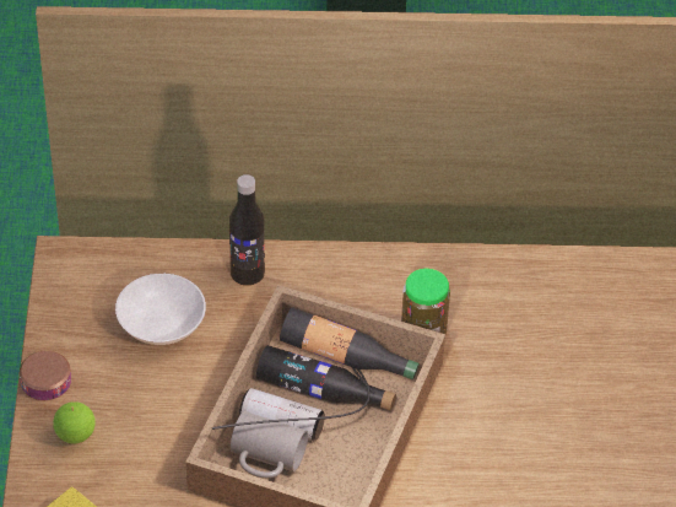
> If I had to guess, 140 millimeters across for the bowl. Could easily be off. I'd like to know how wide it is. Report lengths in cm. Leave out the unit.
15
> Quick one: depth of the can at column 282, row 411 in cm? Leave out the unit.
369
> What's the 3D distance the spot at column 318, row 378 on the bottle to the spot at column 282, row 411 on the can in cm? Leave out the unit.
9
